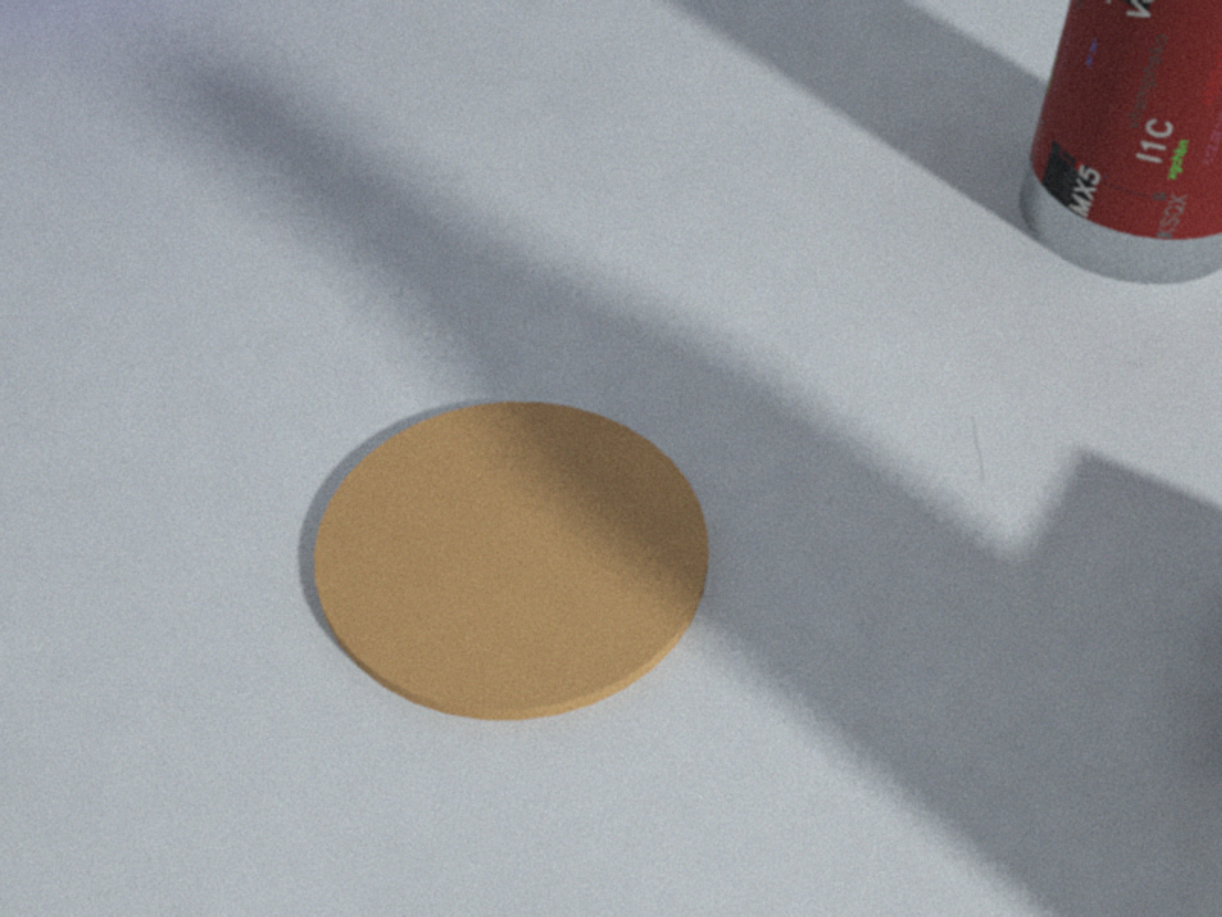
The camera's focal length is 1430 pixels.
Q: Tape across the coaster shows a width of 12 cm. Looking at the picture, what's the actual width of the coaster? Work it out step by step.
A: Actual size ≈ 12.0 cm (given)
No estimate is needed, so the answer is 12.0 cm.
